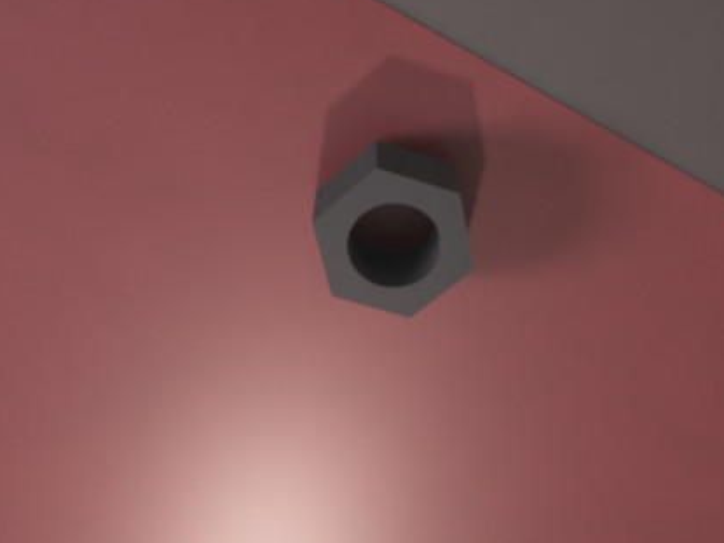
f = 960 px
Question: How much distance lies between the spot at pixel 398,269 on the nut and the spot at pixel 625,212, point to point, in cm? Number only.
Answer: 5.5

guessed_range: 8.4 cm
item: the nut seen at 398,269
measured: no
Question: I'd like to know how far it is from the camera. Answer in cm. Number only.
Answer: 21.8

